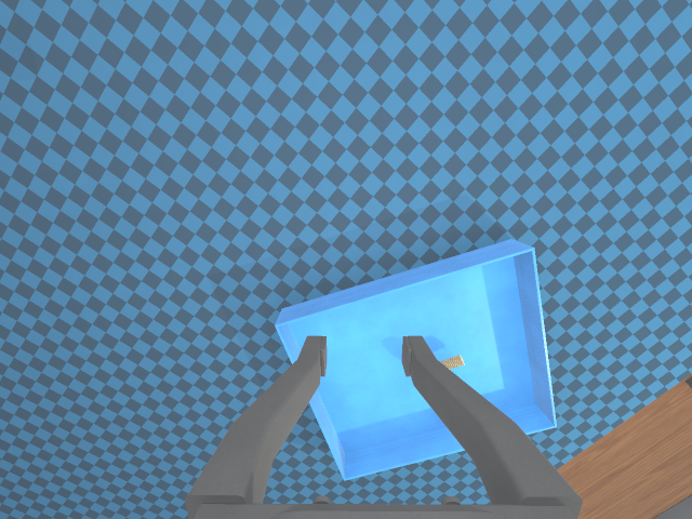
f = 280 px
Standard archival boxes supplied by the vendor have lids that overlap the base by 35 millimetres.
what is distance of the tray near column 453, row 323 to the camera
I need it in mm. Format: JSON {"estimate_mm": 301}
